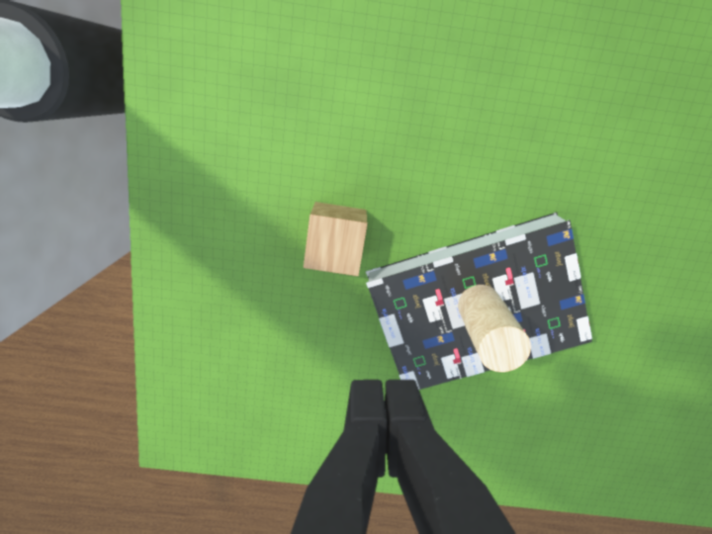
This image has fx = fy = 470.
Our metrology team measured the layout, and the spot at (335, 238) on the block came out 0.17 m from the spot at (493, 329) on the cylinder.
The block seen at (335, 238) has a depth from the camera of 0.46 m.
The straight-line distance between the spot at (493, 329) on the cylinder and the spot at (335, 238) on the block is 0.17 m.
